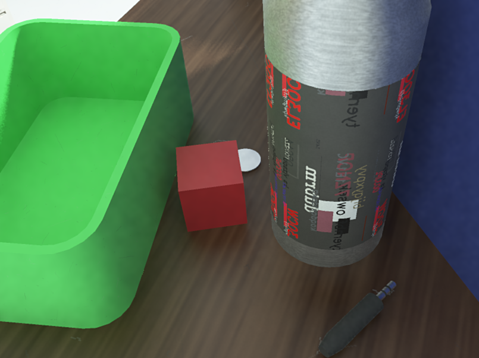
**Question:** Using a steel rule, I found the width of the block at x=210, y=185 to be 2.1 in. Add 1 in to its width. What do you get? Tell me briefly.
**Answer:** That would be 3.1 in.

